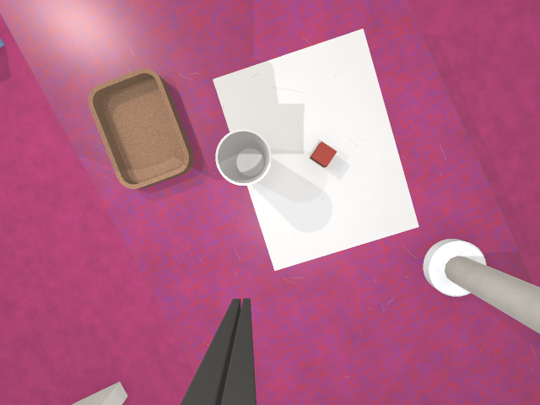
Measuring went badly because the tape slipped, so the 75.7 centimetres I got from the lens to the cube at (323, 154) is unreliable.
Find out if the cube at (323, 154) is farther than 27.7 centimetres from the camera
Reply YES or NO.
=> YES
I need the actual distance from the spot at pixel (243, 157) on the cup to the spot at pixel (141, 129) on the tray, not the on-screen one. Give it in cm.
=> 16.9
